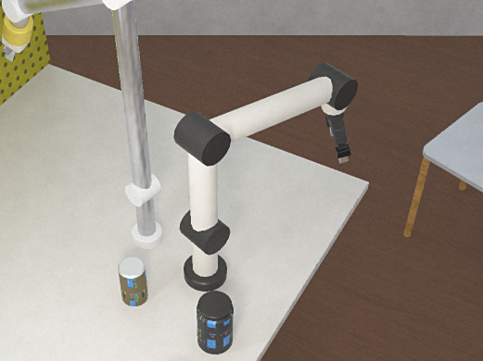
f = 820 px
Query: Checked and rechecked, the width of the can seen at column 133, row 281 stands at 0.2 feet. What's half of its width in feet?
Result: 0.1
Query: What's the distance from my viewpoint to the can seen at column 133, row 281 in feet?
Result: 6
